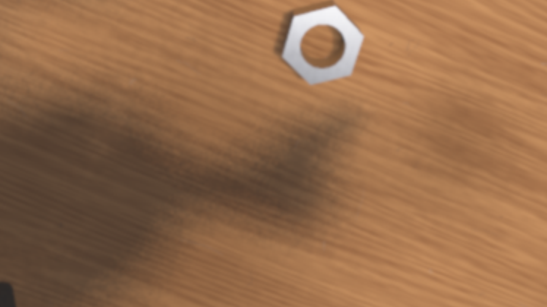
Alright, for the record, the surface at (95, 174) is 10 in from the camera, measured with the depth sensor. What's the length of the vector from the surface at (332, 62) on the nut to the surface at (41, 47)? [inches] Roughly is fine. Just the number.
4
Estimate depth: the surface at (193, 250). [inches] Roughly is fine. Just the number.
10
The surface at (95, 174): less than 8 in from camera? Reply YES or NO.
NO
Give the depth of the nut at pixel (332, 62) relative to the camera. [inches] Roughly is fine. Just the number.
9
